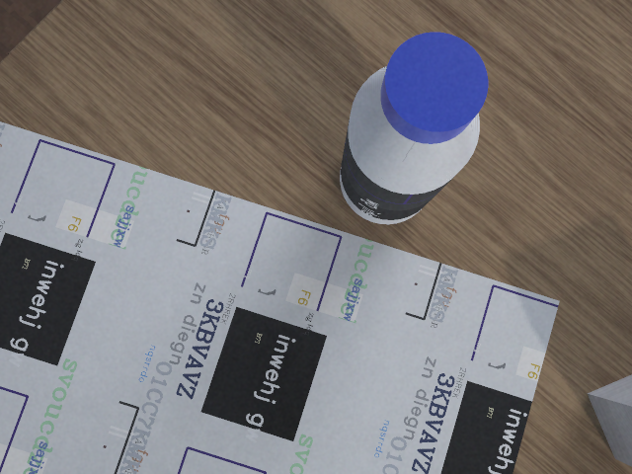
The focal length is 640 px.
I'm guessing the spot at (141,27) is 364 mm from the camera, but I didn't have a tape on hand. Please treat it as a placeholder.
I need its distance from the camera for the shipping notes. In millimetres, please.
325 mm

